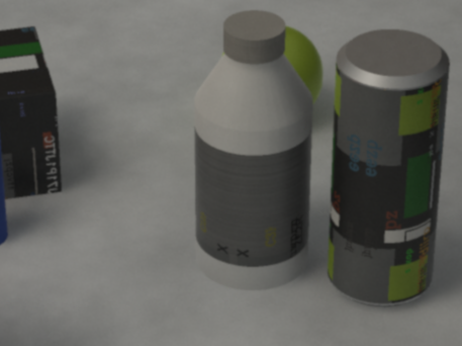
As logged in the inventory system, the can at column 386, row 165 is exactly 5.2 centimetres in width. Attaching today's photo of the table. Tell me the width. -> 5.2 centimetres
